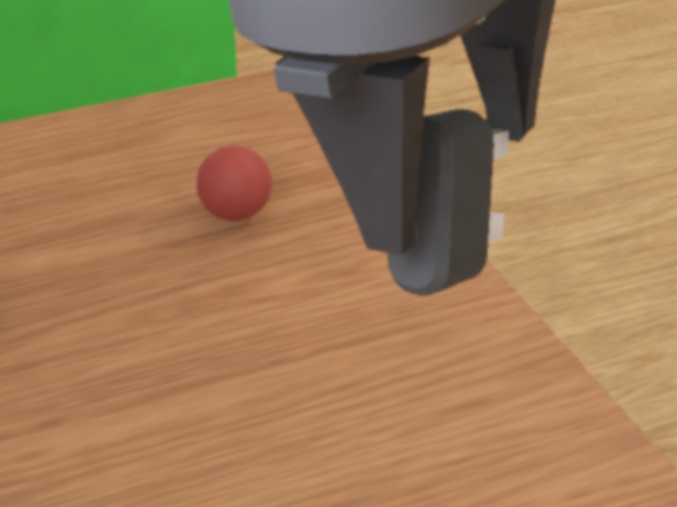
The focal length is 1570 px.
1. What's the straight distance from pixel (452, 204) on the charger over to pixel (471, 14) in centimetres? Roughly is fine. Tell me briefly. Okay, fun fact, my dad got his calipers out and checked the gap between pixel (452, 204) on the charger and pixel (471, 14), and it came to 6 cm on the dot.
That's given as 6 cm.
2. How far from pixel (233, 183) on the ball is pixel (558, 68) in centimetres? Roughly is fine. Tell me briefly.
It comes to 227 cm.
